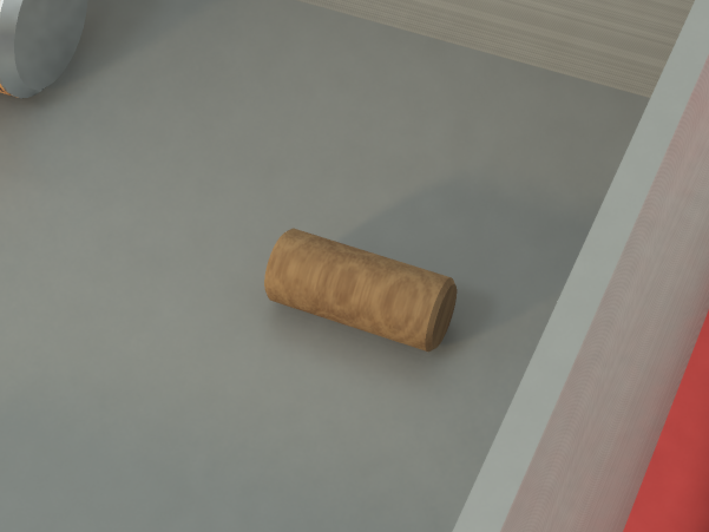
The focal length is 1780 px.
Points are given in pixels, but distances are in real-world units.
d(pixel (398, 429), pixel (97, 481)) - 84 mm
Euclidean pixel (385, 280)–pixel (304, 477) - 60 mm
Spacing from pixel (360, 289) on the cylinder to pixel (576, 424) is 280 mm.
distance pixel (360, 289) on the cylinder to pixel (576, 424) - 280 mm
